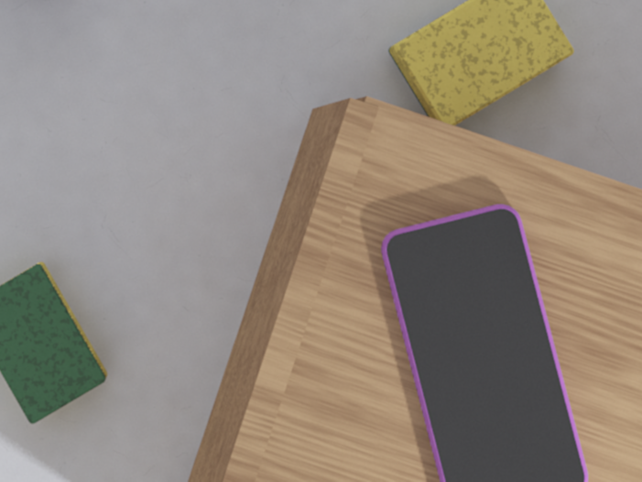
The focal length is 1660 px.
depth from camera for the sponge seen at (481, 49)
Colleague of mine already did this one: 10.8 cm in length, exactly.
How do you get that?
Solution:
Actual size = 10.8 cm, as given
Opposite edges: (413, 91), (549, 9)
Size in the image = √((549 - 413)² + (91 - 9)²) = 159 px
Depth = focal length × actual size / size in the image = 1660 × 10.8 / 159 = 112.8 cm
